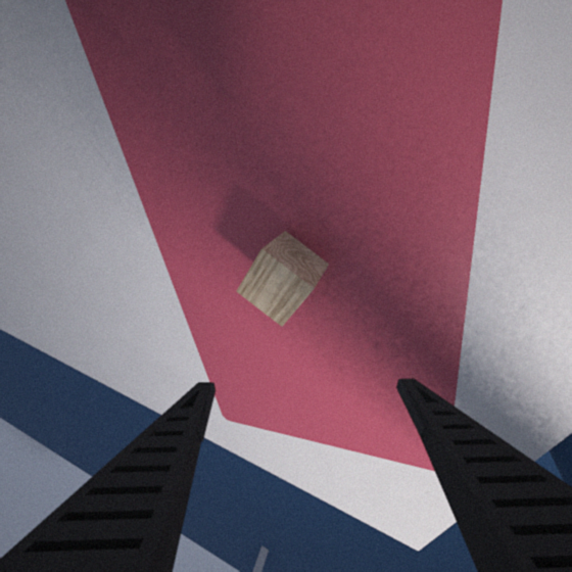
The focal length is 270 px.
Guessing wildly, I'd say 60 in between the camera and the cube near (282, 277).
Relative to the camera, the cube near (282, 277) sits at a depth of 8.1 in.
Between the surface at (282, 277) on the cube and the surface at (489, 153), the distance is 6.2 in.
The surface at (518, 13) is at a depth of 5.5 in.
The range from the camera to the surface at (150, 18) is 8 in.
